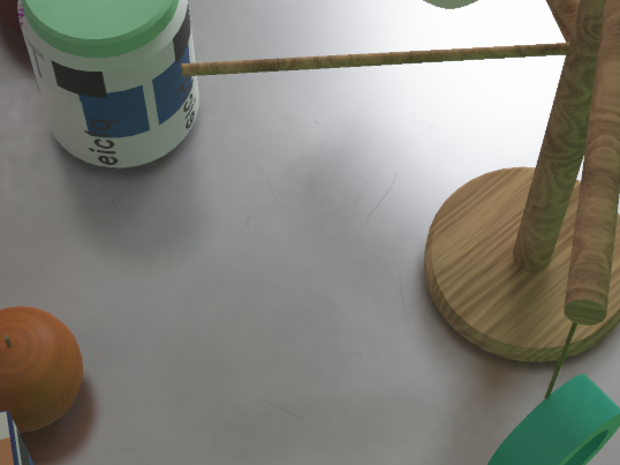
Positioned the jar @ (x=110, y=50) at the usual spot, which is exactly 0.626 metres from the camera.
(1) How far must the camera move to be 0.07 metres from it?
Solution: 0.556 metres
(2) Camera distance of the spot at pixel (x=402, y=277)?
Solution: approximately 0.684 metres
